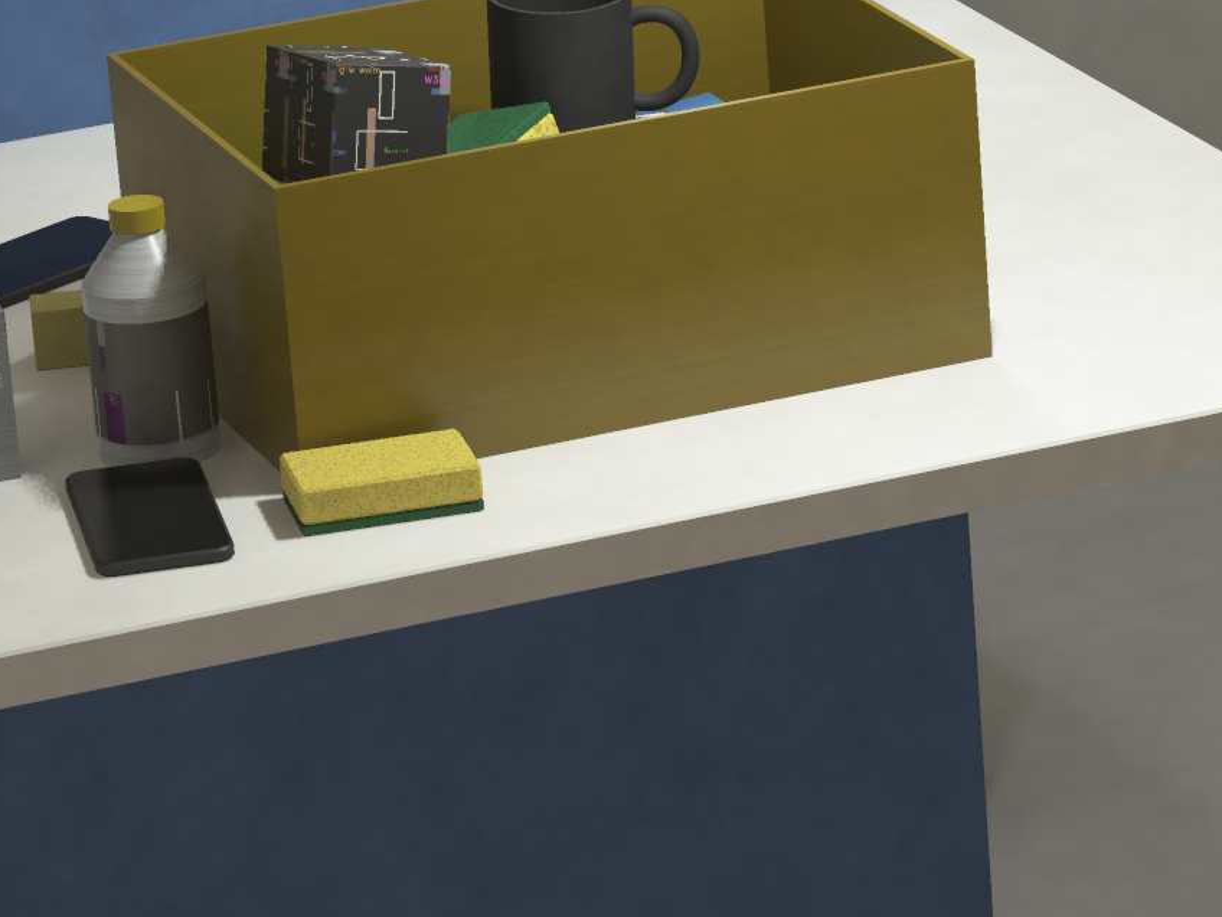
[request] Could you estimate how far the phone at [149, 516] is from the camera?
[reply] 365 centimeters.
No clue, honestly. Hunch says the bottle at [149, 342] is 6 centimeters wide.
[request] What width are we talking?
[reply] About 7 centimeters.
